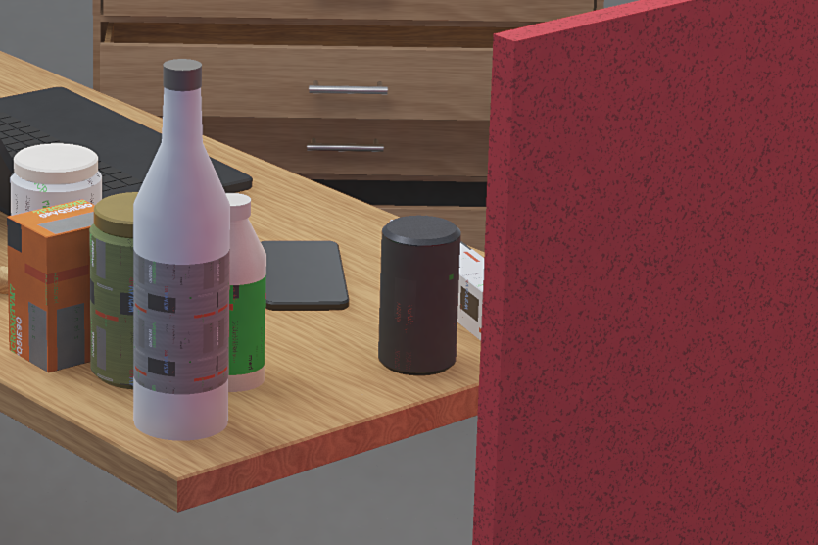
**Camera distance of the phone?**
Around 2.8 m.

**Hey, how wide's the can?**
Just about 0.06 m.

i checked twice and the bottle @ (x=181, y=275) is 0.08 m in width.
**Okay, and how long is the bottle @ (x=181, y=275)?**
0.33 m.

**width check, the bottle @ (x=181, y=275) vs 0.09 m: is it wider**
Nope.

